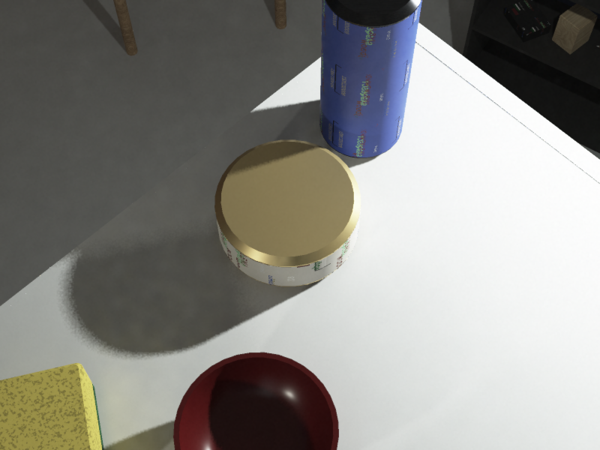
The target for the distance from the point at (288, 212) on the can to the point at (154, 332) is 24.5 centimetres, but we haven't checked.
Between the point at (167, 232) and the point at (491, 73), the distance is 191.9 centimetres.
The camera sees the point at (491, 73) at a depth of 239.3 centimetres.
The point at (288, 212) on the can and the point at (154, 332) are 10.4 centimetres apart.
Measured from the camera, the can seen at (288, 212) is 56 centimetres away.
